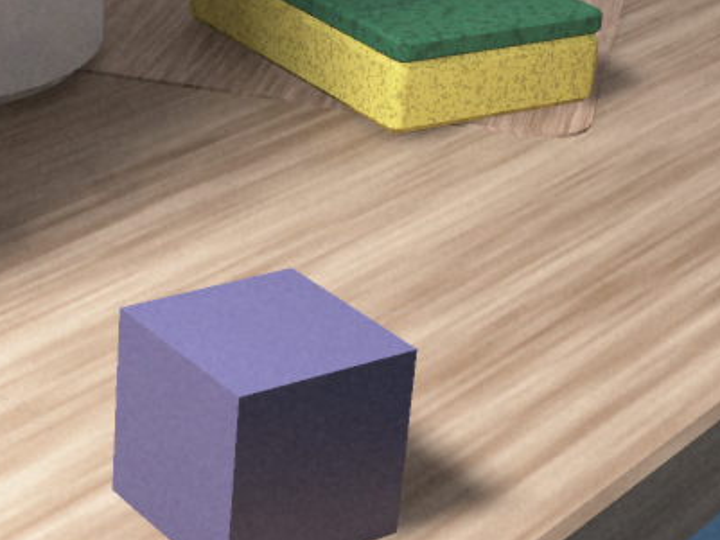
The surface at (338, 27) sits 0.535 meters from the camera.
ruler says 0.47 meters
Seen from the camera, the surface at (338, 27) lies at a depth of 0.47 meters.
